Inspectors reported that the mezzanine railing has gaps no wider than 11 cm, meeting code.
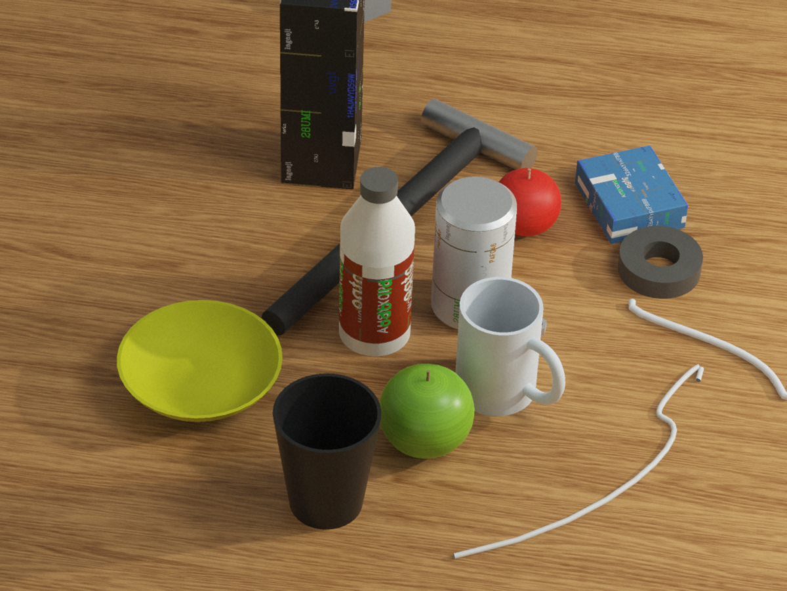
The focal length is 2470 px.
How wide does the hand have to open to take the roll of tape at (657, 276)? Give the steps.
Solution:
Depth: about 212.2 cm
Opposite edges: (619, 256), (701, 268)
Apparent span = sqrt((701 - 619)^2 + (268 - 256)^2) = 83 px
Physical span = depth * apparent span / focal length = 212.2 * 83 / 2470 = 7.1 cm
